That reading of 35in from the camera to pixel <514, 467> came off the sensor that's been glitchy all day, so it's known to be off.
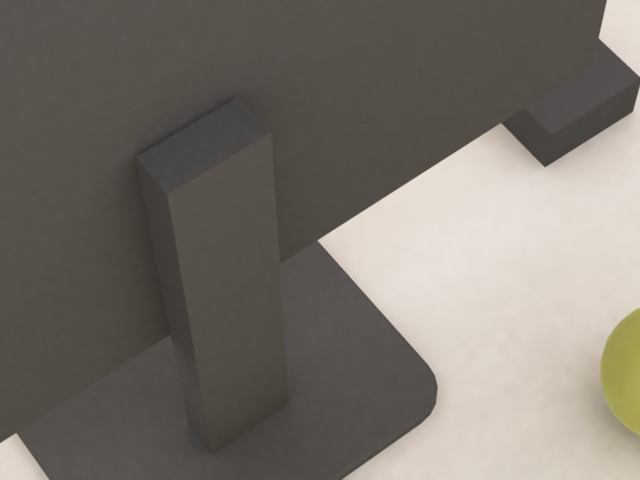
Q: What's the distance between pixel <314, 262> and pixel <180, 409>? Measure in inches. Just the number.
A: 5
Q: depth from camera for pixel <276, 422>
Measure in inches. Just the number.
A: 35.1
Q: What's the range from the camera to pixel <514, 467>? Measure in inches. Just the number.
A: 34.8
